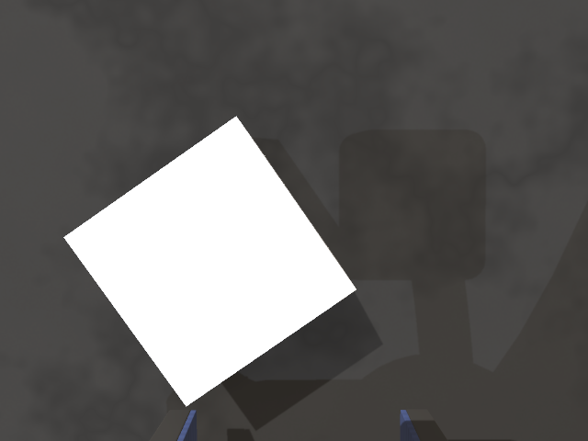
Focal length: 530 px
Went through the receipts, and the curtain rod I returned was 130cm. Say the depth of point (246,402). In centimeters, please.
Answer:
18cm
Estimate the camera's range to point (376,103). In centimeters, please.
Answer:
17.5cm
